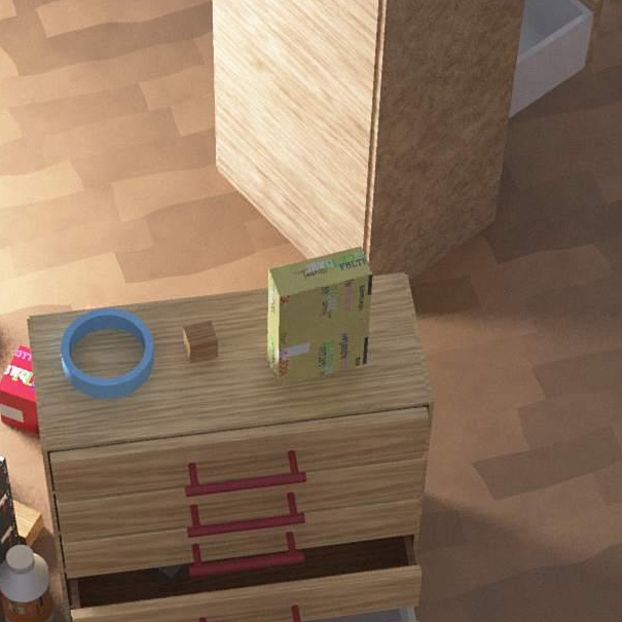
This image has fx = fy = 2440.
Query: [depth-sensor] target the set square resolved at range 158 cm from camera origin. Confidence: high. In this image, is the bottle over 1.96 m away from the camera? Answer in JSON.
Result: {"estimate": true}
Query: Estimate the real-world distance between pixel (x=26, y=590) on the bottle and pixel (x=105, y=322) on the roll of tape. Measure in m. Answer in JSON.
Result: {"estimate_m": 0.37}
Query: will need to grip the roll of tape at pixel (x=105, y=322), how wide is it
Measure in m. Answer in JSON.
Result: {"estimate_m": 0.09}
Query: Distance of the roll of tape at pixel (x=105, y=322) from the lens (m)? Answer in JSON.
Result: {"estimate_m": 2.45}
